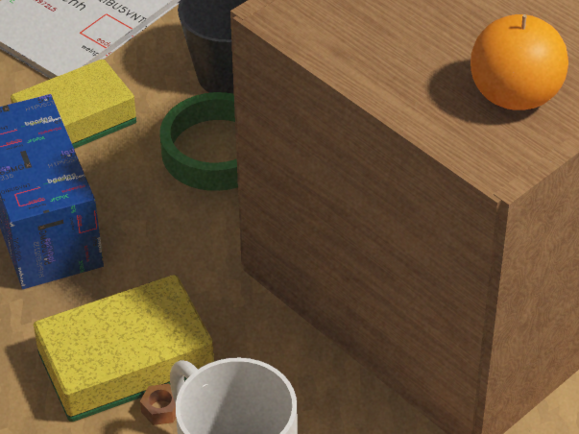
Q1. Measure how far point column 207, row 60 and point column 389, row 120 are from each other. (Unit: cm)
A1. 39cm

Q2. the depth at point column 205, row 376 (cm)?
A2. 116.7cm

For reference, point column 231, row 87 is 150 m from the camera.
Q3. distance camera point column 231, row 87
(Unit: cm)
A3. Roughly 148.2cm. The 150 m figure must have the wrong number or unit.

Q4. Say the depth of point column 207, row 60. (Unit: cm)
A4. 145.9cm

